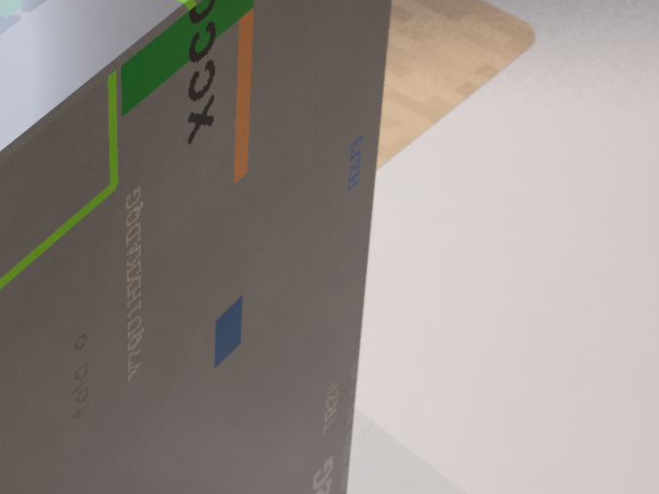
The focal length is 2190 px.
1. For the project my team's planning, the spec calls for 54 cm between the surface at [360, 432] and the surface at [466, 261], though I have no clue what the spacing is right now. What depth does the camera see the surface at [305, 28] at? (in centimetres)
~29.9 cm.
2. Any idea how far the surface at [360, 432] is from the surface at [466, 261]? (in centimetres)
~45.8 cm.
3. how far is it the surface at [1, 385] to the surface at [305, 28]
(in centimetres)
~6.7 cm.
